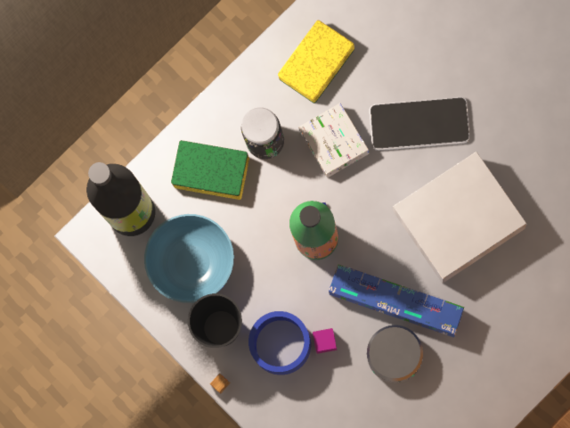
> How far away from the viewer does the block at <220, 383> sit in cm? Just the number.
276
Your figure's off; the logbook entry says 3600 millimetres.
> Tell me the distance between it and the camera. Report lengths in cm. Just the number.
360
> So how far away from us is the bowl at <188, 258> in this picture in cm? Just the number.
367
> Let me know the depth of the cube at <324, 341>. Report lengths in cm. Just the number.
359
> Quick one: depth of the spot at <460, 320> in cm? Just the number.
360
